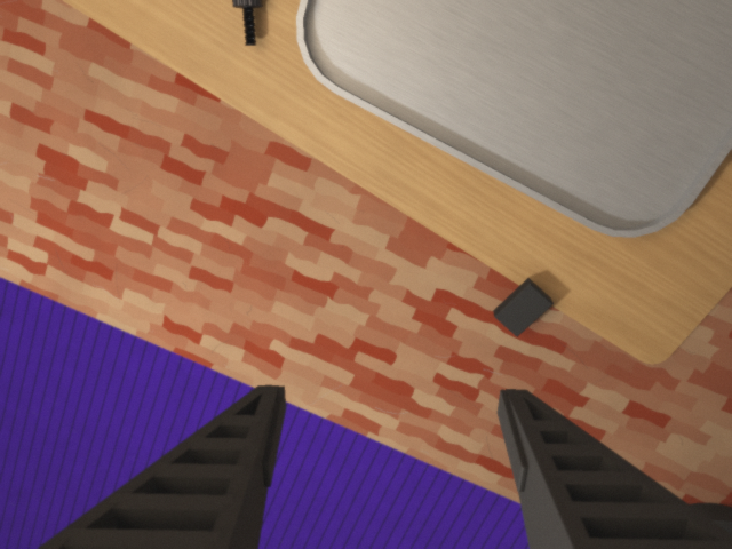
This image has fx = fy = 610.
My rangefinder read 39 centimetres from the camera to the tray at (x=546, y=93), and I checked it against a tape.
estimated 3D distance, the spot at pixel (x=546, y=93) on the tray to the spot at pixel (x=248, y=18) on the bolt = 20 centimetres
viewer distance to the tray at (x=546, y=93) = 39 centimetres
